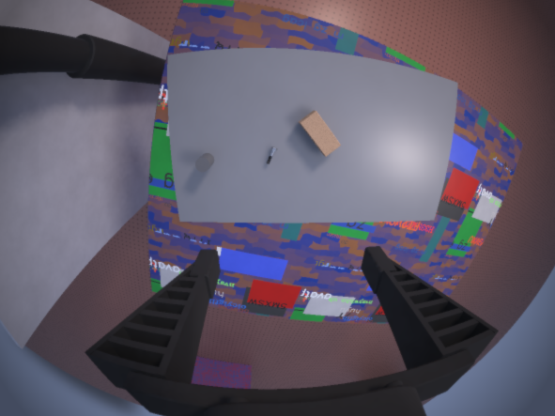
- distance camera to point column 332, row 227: 458 mm
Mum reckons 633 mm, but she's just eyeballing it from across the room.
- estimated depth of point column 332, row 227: 458 mm
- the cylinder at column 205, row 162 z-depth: 357 mm
